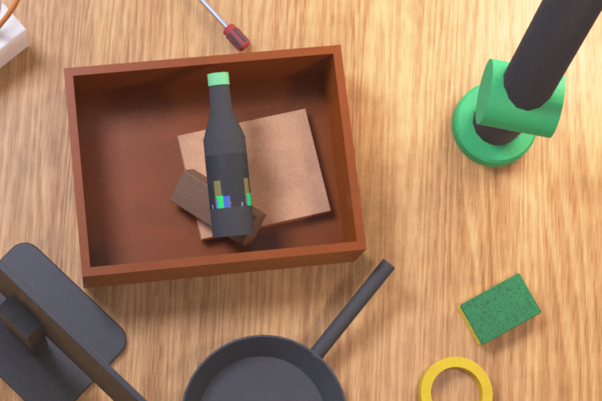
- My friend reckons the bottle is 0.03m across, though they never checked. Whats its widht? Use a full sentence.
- The true width of the bottle is 0.06m.
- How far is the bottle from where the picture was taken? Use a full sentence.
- The depth at the bottle is 2.34m.
